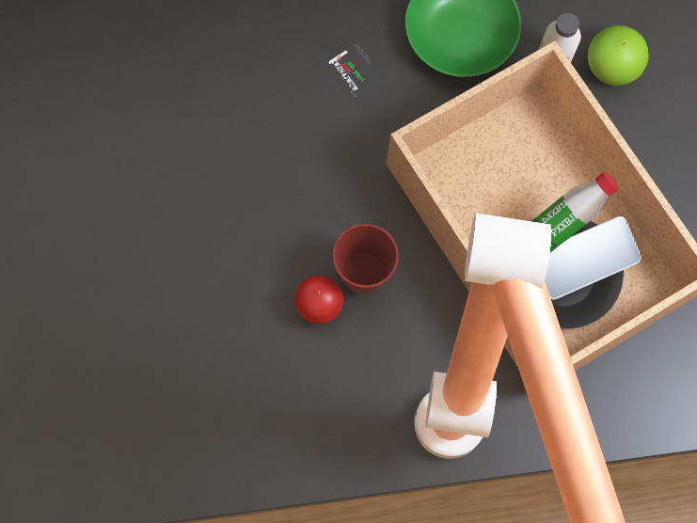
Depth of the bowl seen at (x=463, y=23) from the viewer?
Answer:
about 2.07 m
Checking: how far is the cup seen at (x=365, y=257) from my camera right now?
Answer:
about 1.97 m
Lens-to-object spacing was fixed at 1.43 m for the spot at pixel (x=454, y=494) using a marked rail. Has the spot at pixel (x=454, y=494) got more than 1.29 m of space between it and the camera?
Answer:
yes
